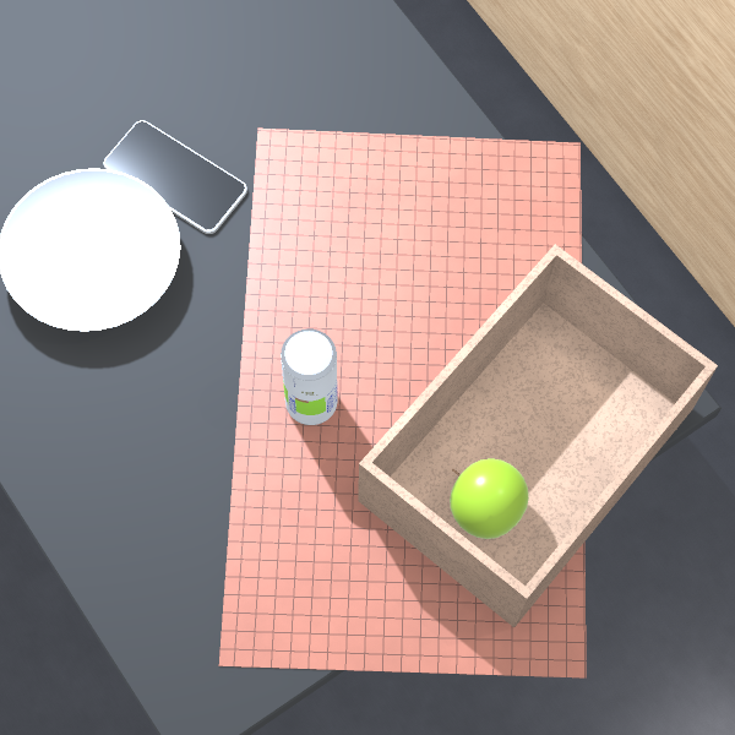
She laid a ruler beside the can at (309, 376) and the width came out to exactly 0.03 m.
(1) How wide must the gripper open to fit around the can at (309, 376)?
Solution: 0.03 m.
